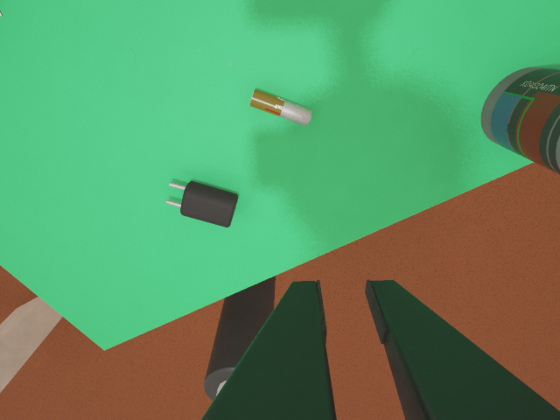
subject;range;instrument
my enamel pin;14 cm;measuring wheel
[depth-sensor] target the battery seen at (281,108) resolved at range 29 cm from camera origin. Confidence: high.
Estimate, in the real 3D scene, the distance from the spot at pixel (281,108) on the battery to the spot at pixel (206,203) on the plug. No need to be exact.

12 cm

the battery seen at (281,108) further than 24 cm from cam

yes

